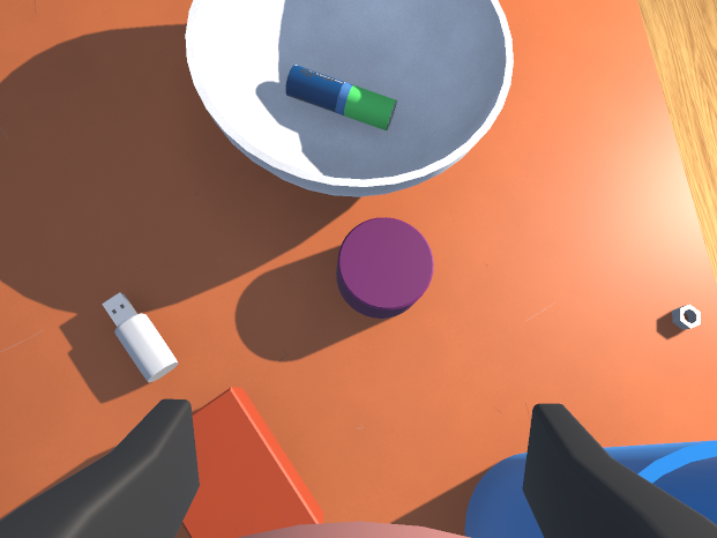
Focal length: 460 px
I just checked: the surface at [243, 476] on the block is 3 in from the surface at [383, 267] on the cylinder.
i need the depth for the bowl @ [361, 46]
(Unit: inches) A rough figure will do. approximately 8 in
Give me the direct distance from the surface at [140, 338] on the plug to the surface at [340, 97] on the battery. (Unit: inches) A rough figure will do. approximately 4 in
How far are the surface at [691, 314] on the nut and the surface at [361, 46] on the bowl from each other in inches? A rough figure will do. approximately 7 in
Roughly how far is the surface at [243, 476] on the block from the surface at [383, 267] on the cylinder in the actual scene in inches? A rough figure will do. 3 in
